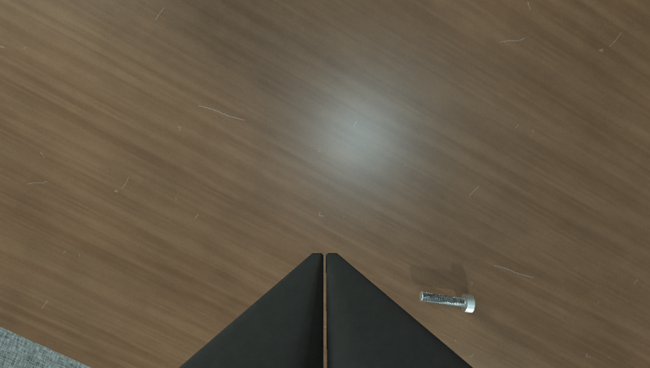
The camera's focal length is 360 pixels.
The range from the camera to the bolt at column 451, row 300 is 9 inches.
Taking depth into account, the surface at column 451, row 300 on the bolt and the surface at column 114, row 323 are 9 inches apart.
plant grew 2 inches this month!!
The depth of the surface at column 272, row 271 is 9.3 inches.
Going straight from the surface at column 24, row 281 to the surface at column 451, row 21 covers 12.5 inches.
